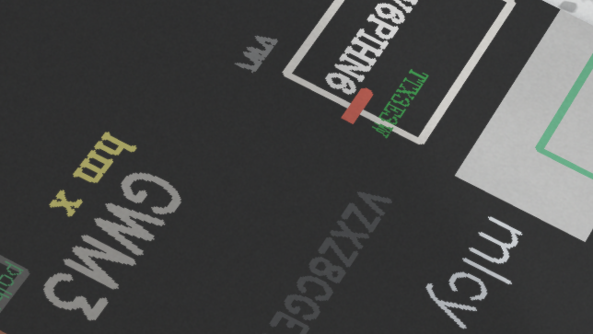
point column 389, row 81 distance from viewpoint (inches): 22.6
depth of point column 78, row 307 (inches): 20.5
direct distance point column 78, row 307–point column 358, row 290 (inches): 1.8
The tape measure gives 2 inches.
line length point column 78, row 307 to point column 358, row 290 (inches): 2
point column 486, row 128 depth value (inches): 24.7
